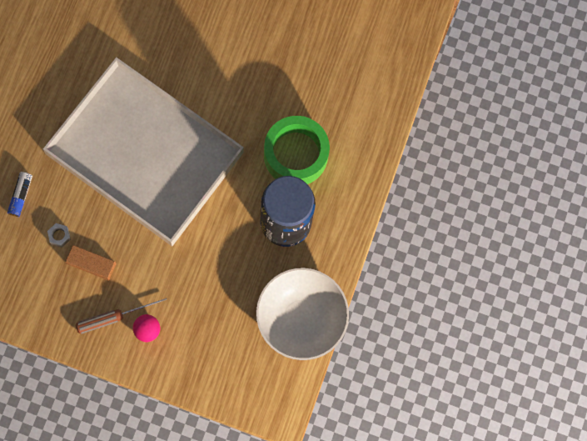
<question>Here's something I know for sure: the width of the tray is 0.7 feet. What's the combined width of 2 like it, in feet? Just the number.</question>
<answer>1.4</answer>
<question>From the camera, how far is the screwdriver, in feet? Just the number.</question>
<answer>5.9</answer>
